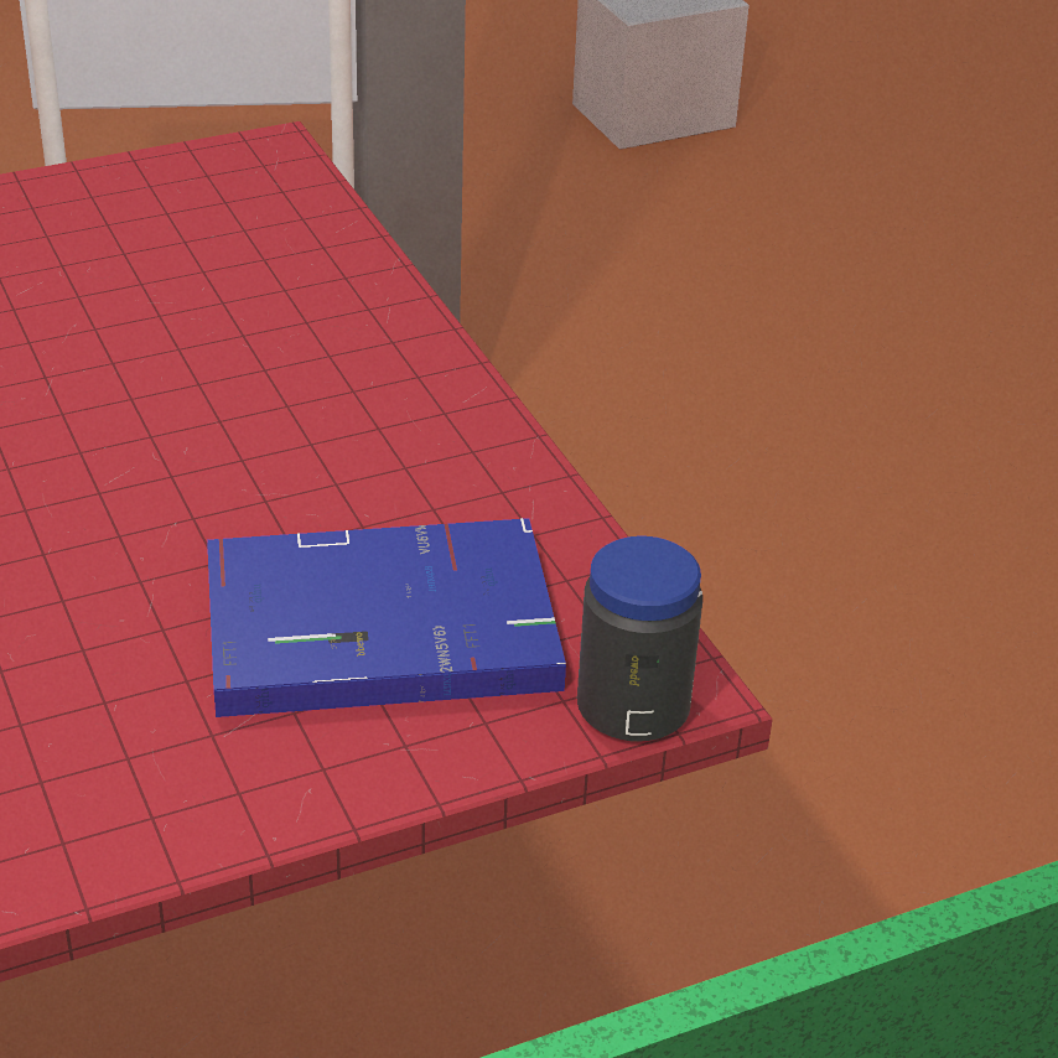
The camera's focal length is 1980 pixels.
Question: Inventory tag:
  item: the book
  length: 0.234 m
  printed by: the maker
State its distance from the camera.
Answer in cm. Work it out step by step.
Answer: Physical size: about 23.4 cm (from the question)
Opposite edges: (210, 628), (550, 605)
Apparent size = sqrt((550 - 210)^2 + (628 - 605)^2) = 341 px
Distance from the camera = focal length * physical size / apparent size = 1980 * 23.4 / 341 = 135.9 cm
